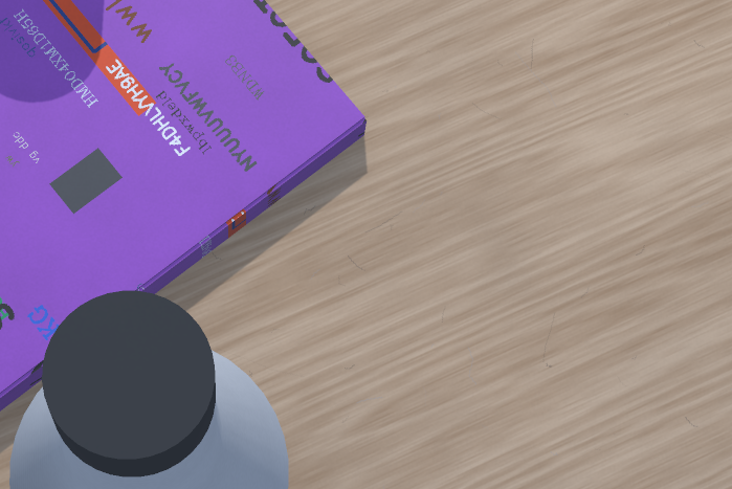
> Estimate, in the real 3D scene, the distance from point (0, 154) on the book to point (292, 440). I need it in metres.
Around 0.116 meters
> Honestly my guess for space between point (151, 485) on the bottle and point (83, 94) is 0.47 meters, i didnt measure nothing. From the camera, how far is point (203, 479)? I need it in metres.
Around 0.416 meters
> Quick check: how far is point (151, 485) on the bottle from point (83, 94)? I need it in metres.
Around 0.241 meters
